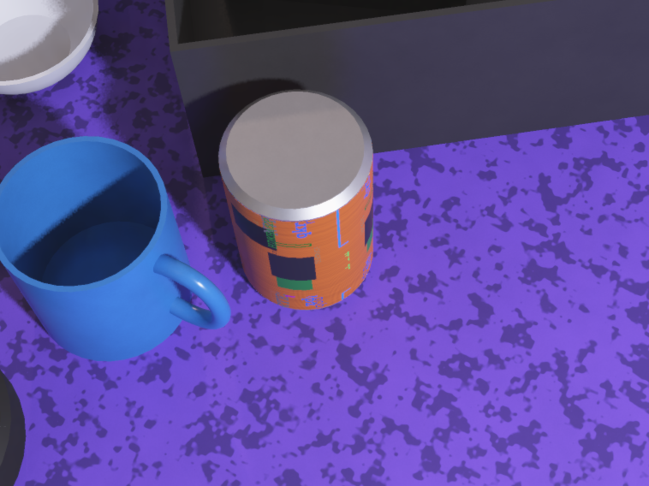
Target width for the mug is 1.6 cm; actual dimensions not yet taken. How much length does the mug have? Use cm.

12.1

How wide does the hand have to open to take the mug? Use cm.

8.2

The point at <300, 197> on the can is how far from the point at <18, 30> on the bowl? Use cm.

28.1

